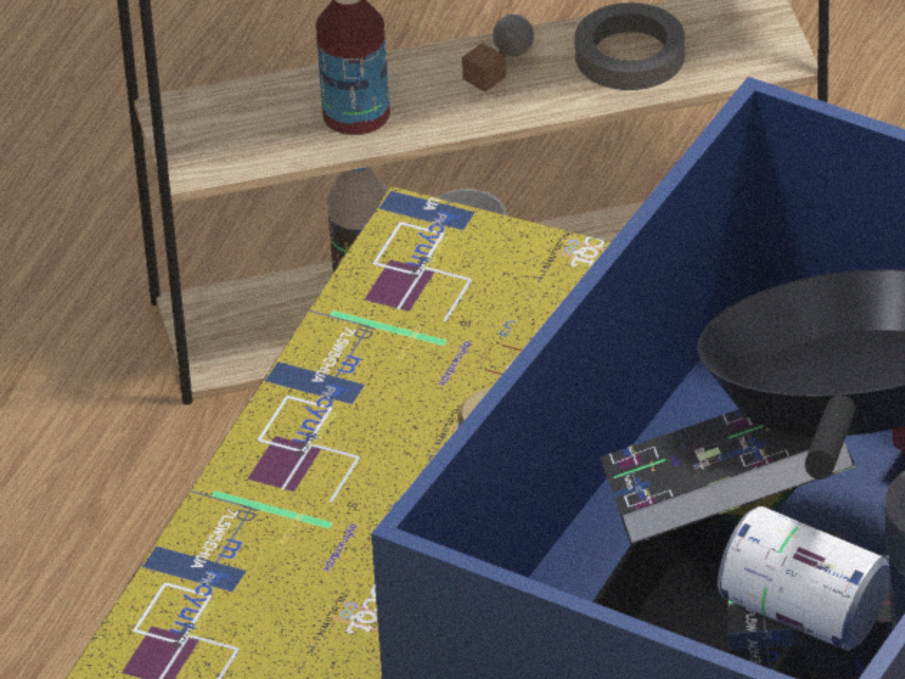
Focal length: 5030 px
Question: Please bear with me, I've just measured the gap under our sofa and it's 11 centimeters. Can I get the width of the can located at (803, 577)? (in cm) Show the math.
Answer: Distance from the camera: about 371.4 cm
Opposite edges: (784, 623), (822, 532)
Size in pixels = sqrt((822 - 784)^2 + (623 - 532)^2) = 99 px
Real size = distance from the camera * size in pixels / focal length = 371.4 * 99 / 5030 = 7.3 cm
